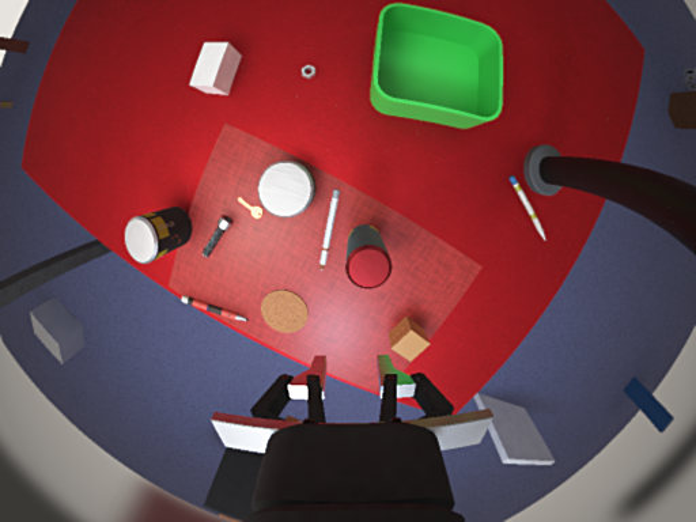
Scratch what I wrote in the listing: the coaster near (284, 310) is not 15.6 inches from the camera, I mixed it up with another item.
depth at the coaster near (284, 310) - 18.5 inches.
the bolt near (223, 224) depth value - 15.9 inches.
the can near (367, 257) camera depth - 11.8 inches.
